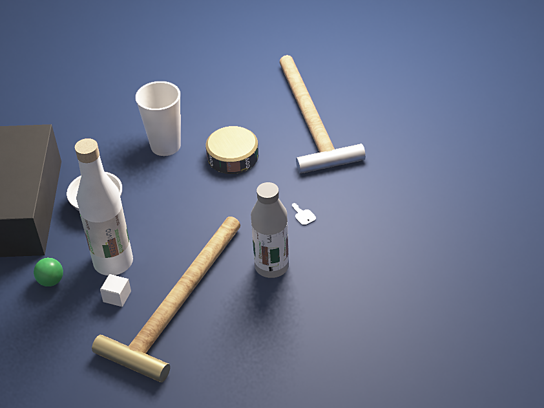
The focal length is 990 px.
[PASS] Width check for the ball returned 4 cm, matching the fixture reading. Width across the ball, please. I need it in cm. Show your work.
Actual size ≈ 4.0 cm (from the question)
Answer: 4.0 cm
